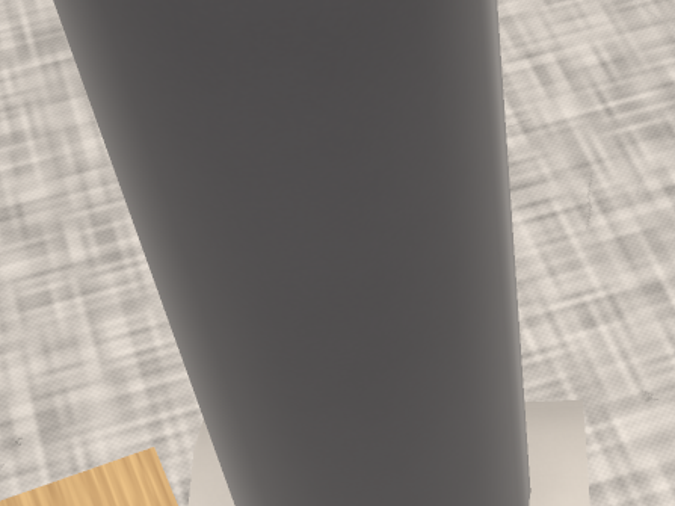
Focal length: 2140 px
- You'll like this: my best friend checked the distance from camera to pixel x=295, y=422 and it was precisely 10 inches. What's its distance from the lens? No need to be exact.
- 10 inches
